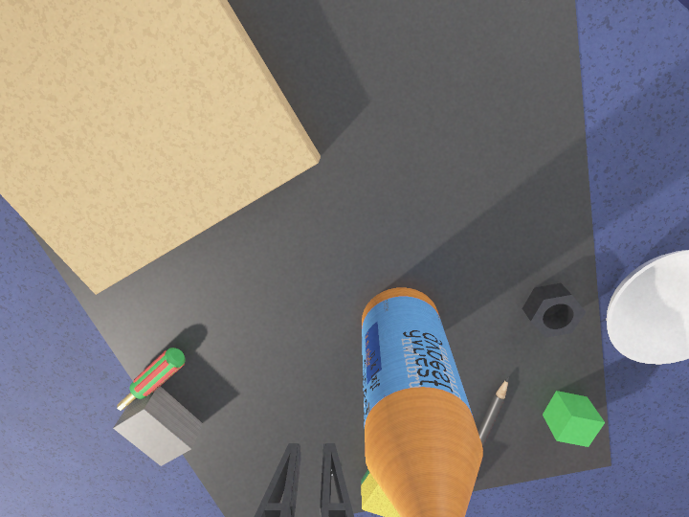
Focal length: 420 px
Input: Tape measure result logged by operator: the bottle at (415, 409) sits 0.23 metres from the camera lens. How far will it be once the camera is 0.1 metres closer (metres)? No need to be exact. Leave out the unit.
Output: 0.13
